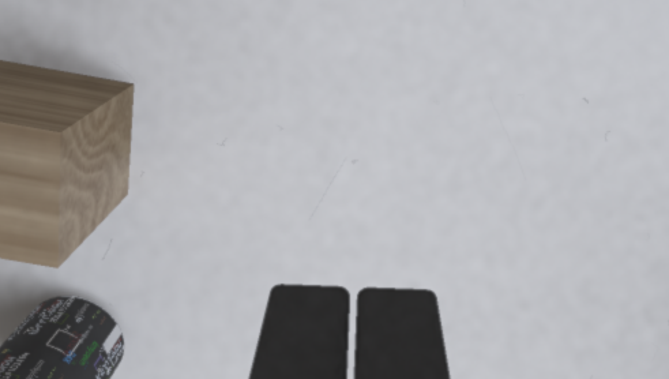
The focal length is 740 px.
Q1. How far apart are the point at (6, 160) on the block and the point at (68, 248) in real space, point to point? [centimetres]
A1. about 4.4 cm

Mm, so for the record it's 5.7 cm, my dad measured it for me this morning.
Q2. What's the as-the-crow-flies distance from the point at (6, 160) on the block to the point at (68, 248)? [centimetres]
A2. 5.7 cm

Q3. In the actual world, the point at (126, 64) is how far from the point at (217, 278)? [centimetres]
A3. about 14.9 cm

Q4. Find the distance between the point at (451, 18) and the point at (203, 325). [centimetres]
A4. about 26.1 cm

